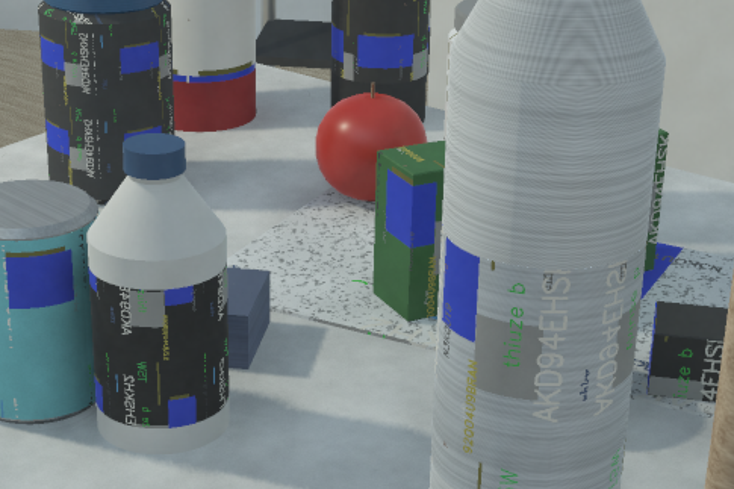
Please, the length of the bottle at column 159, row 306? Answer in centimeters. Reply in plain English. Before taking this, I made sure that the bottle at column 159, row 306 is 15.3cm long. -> The span of the bottle at column 159, row 306 along its longest direction is 15.3cm.
